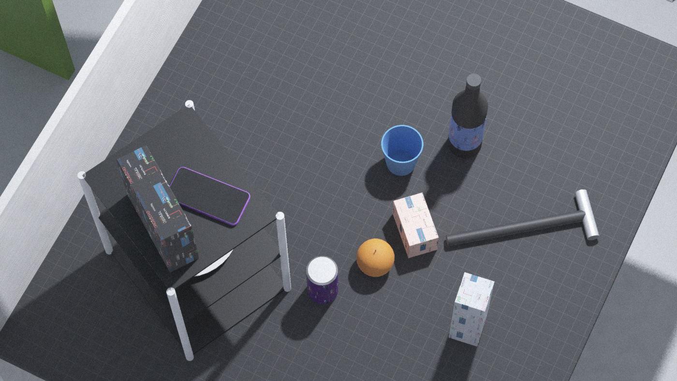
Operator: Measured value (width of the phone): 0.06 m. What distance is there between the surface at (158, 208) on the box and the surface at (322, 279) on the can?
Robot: 0.43 m
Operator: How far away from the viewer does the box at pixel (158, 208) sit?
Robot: Depth: 2.42 m.
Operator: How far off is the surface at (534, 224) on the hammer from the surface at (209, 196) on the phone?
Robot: It comes to 0.63 m.
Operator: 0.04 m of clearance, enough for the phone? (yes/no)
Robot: no
